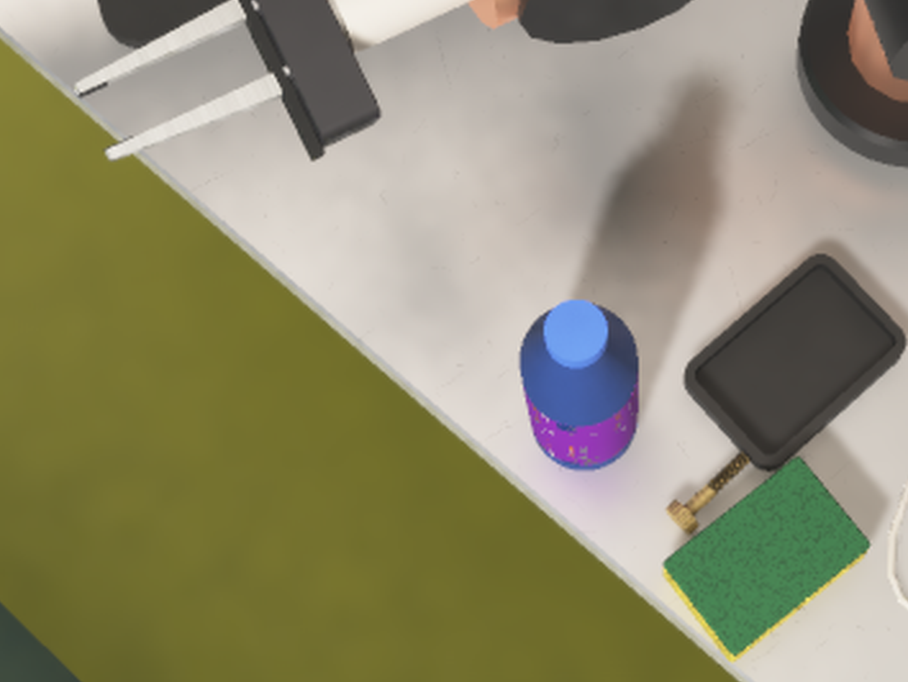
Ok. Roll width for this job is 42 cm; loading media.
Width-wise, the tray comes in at 7.5 cm.
